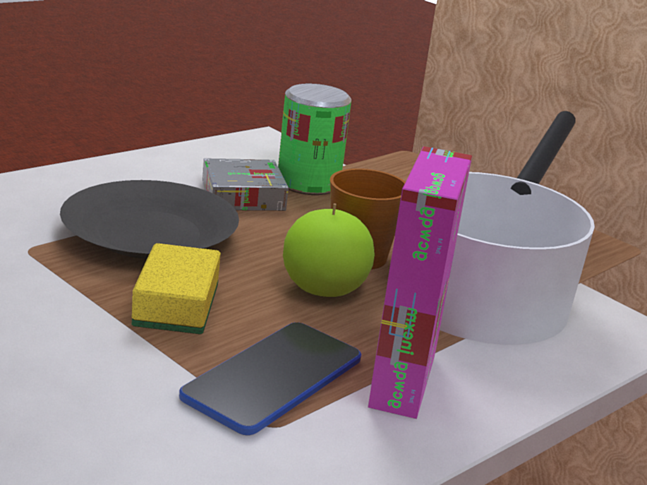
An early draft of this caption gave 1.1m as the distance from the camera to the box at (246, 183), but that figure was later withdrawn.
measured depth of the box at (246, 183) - 1.075m
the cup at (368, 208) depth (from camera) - 0.945m
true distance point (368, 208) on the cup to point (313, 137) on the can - 0.188m
